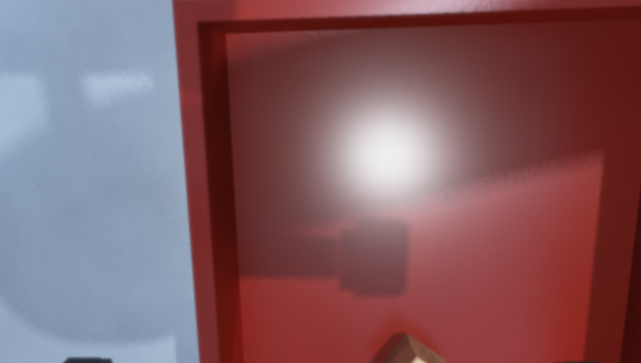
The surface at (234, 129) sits 20 cm from the camera.
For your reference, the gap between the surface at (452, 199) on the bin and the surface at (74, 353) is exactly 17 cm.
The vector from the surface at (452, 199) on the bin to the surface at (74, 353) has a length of 17 cm.
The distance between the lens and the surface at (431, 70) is 20 cm.
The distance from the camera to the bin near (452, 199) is 21 cm.
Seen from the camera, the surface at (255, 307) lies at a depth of 22 cm.
